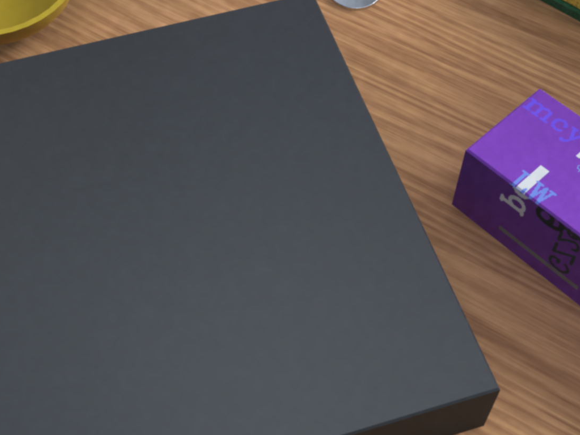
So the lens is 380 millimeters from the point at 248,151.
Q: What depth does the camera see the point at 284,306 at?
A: roughly 342 millimeters
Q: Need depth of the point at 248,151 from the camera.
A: 380 millimeters
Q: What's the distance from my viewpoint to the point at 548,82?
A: roughly 445 millimeters
